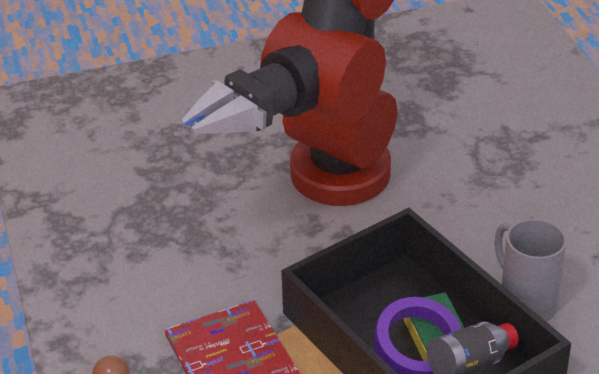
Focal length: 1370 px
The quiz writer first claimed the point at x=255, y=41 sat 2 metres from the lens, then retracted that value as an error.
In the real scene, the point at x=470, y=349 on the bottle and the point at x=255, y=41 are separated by 0.83 metres, point to point.
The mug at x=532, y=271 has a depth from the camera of 1.65 metres.
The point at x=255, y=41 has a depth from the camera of 2.21 metres.
